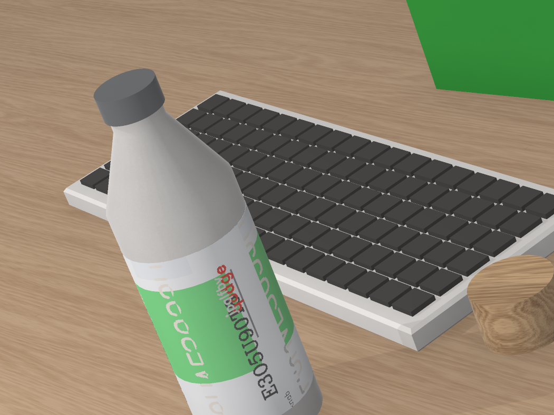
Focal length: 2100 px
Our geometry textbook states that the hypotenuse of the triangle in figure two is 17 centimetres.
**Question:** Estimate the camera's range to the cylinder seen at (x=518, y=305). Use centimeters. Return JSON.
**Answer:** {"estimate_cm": 99.9}

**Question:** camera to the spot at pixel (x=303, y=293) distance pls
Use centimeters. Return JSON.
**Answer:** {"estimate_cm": 111.4}

